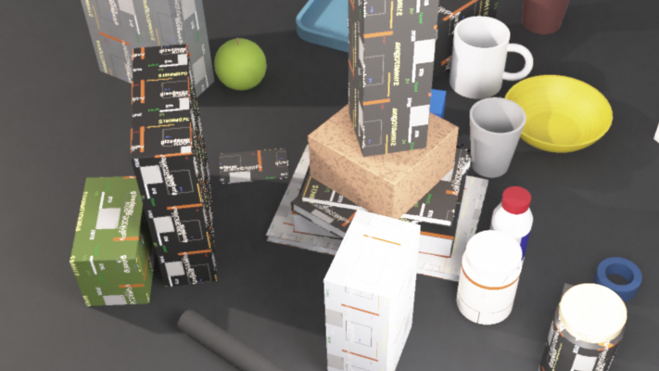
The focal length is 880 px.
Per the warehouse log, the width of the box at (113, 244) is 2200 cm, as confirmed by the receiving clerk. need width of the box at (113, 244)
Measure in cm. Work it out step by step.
2200 cm can't be right, so I'll go by the picture.
Distance ≈ 94.9 cm
Edge pixels: (73, 242), (151, 239)
Size in pixels = √((151 − 73)² + (242 − 239)²) = 78 px
Actual size = distance × size in pixels / focal length = 94.9 × 78 / 880 = 8.4 cm
